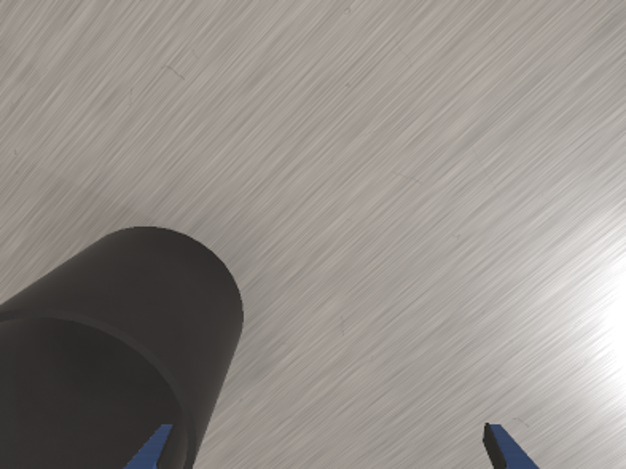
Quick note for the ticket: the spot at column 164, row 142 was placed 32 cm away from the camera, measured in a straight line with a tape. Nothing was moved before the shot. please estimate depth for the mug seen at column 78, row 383 The camera is 33 cm from the mug seen at column 78, row 383.
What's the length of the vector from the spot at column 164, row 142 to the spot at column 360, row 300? I get 16.1 cm.
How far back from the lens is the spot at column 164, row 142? Using the given value, 32 cm.
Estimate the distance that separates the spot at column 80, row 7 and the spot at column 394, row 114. Straight line: 18.9 cm.
